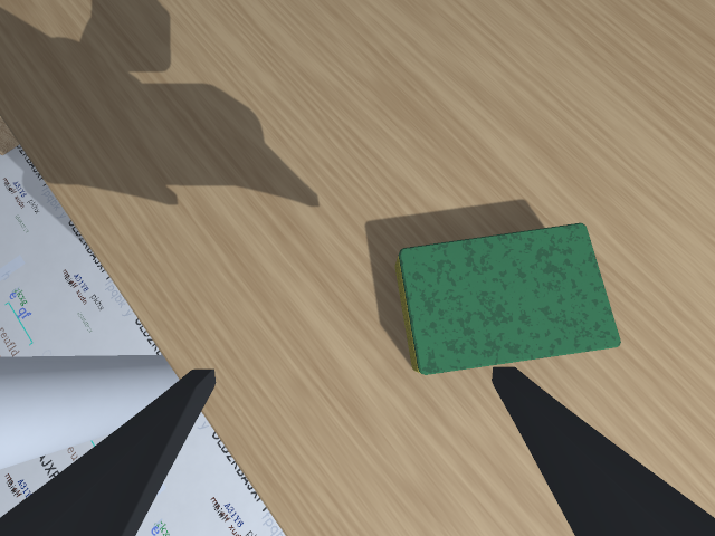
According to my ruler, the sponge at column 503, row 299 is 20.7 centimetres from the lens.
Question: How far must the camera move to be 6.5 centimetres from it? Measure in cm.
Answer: 14.2 centimetres.

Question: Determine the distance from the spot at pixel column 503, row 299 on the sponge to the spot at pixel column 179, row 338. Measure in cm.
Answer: 20.7 centimetres.

